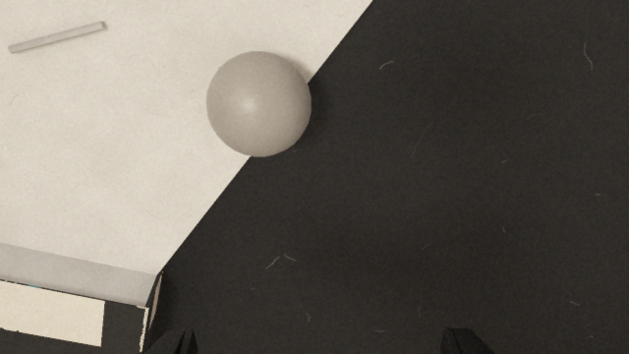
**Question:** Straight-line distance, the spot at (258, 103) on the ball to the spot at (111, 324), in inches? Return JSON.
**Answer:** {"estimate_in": 6.6}

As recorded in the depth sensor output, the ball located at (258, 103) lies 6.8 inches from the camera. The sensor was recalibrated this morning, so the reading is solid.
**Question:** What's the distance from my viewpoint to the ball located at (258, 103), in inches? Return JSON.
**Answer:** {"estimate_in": 6.8}

